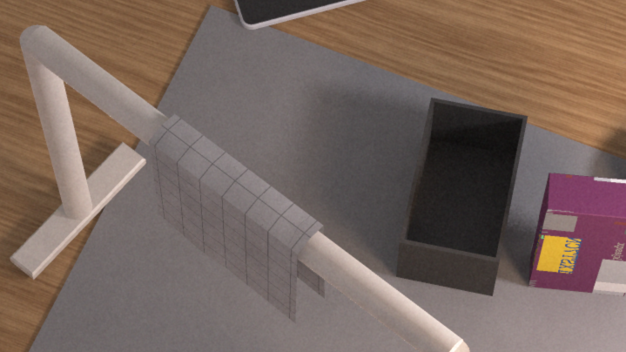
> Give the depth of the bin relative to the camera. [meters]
~1.94 m
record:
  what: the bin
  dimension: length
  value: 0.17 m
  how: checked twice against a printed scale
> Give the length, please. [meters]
0.17 m
